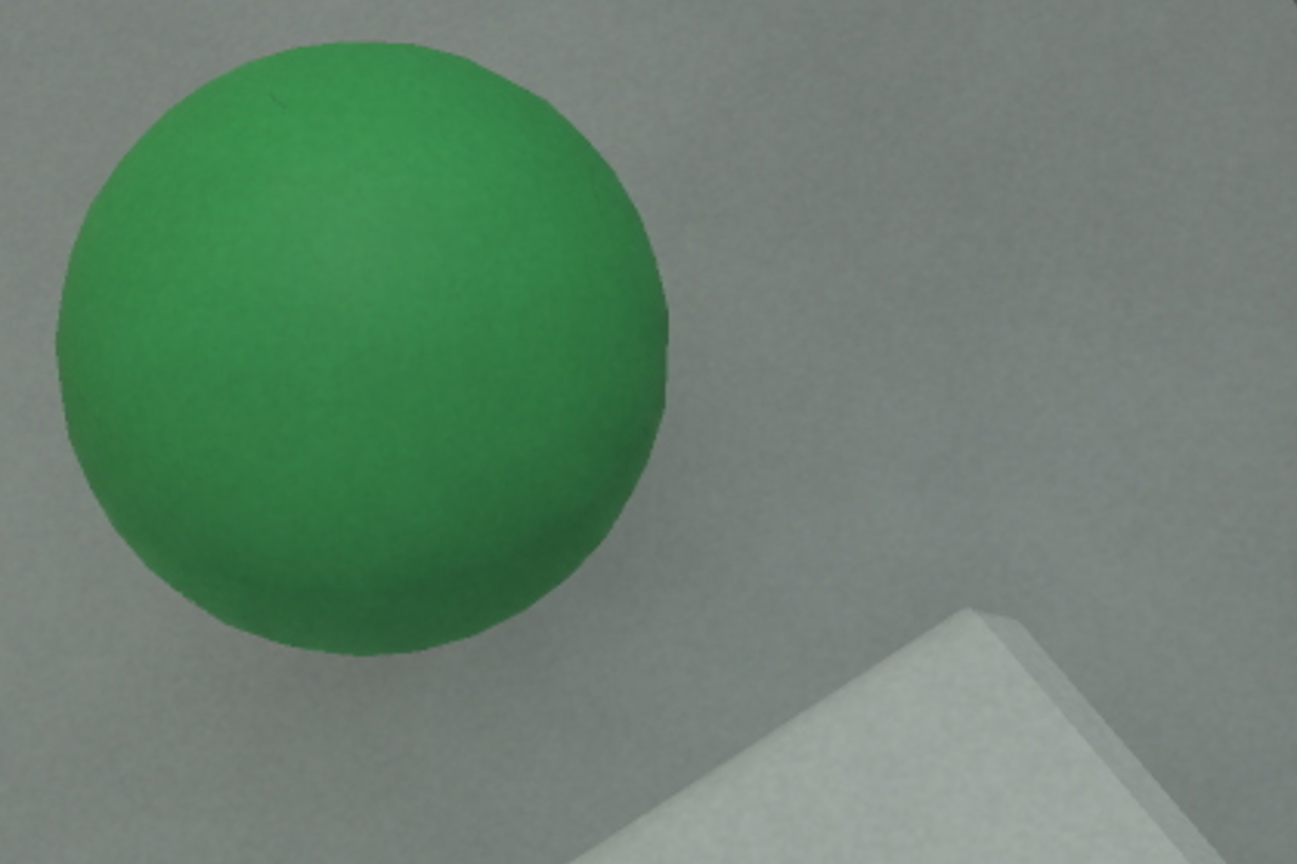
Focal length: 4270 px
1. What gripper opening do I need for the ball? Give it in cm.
4.1 centimetres.
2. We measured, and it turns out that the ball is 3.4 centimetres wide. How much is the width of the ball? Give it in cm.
3.4 centimetres.
